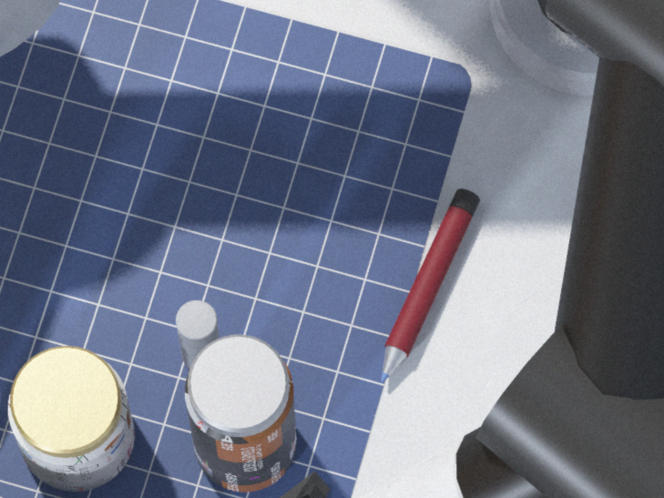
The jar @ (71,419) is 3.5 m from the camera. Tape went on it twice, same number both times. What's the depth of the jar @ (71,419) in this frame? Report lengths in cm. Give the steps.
Distance ≈ 350.0 cm, as given
There's nothing to calculate: the depth is 350.0 cm.
